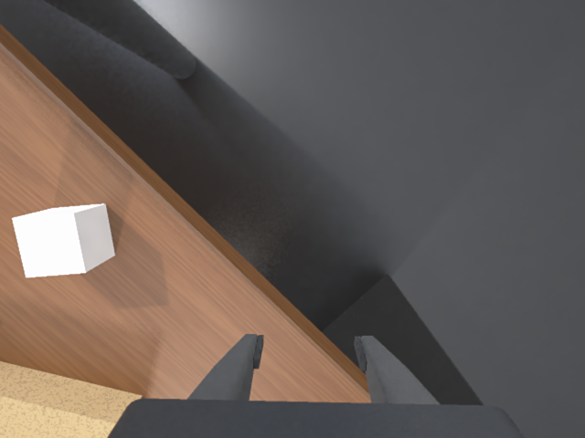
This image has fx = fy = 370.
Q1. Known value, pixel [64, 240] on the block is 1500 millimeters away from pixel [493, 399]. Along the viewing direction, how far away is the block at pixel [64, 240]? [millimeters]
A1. about 199 millimeters

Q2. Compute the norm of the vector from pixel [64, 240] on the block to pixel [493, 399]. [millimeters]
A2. 1500 millimeters

